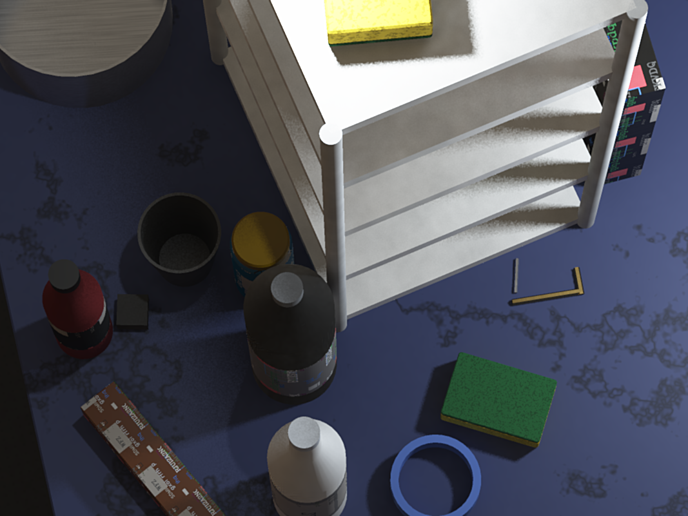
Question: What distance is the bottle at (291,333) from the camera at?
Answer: Approx. 306 cm.

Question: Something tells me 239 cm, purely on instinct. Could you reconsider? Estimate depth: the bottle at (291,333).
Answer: Approx. 306 cm.

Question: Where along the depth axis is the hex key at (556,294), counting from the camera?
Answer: Approx. 332 cm.

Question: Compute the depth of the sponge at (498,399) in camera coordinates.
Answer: Approx. 327 cm.

